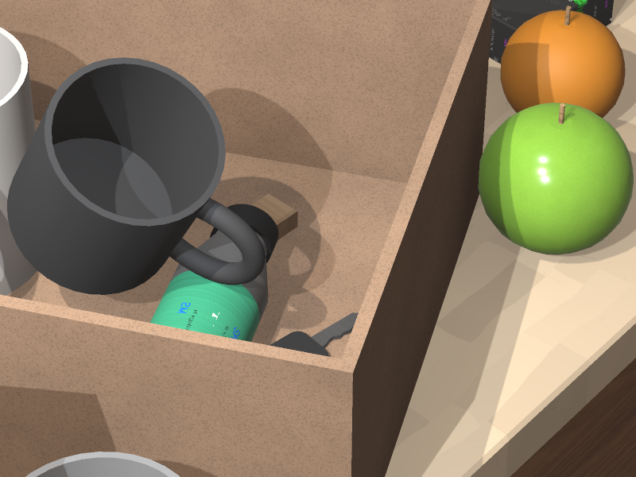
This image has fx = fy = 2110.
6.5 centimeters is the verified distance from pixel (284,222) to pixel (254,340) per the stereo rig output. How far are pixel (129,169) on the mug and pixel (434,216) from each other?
12.6 centimeters.
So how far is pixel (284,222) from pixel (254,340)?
6.5 centimeters.
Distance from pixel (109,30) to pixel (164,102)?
12.1 centimeters.
